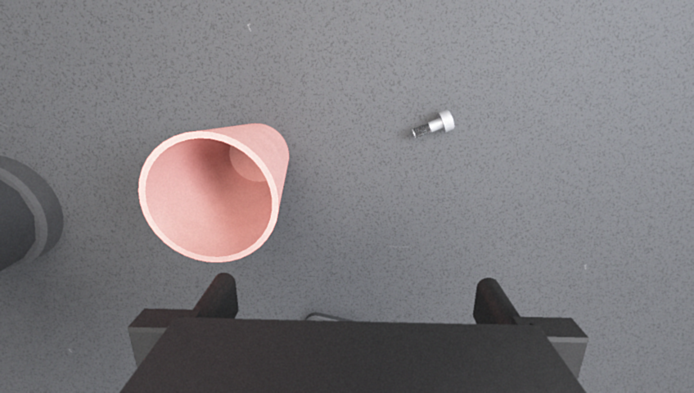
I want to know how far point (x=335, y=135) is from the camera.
27.5cm
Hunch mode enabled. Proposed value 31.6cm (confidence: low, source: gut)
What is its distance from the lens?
27.5cm
